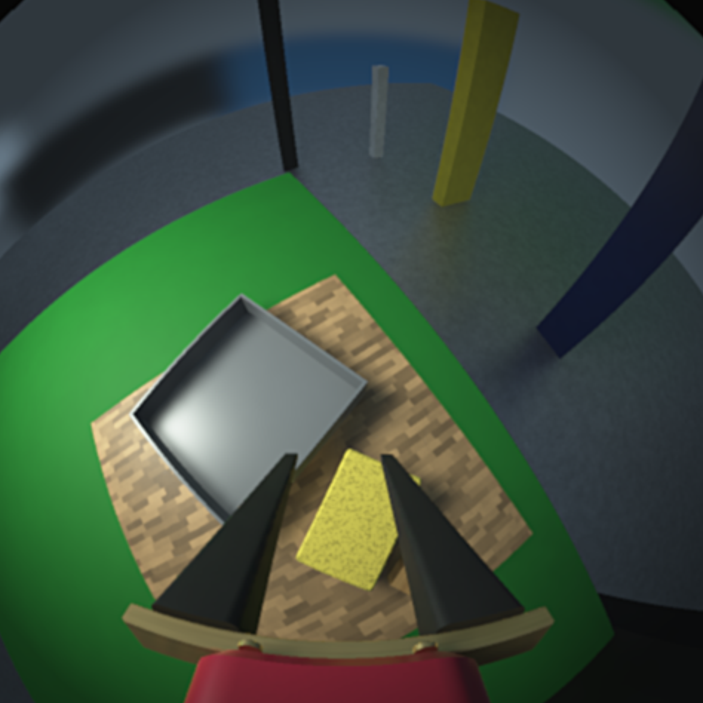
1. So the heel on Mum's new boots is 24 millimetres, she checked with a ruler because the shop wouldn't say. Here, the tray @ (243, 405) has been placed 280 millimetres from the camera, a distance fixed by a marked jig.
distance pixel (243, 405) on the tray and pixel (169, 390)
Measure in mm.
Around 89 millimetres
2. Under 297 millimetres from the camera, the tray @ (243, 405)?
Yep
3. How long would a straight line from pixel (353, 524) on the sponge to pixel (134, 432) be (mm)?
Around 251 millimetres
